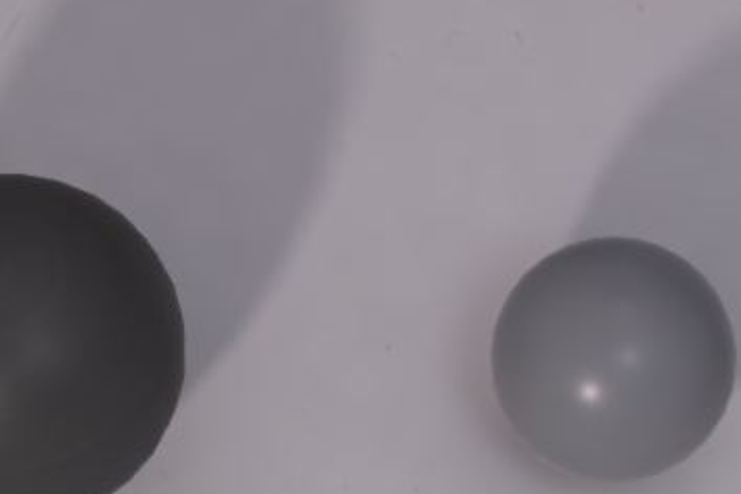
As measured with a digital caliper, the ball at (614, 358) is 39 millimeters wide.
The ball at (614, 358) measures 39 millimeters across.
